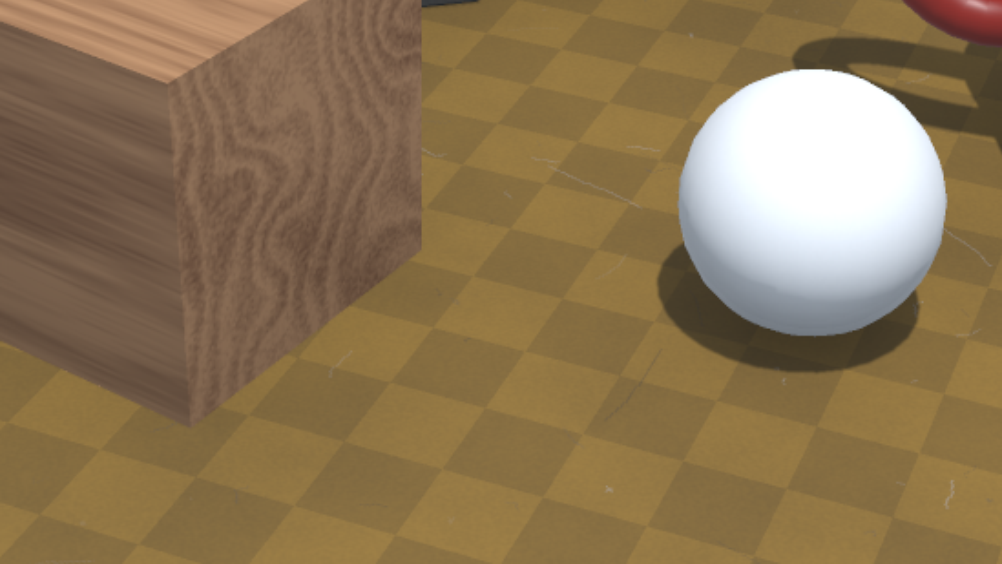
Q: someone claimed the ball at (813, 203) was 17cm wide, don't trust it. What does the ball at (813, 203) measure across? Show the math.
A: Depth ≈ 35.5 cm
Edge pixels: (679, 202), (946, 202)
Apparent size = 946 − 679 = 267 px
Focal length ≈ 2260 px
True size = depth × apparent size ÷ focal length = 35.5 × 267 ÷ 2260 = 4.2 cm
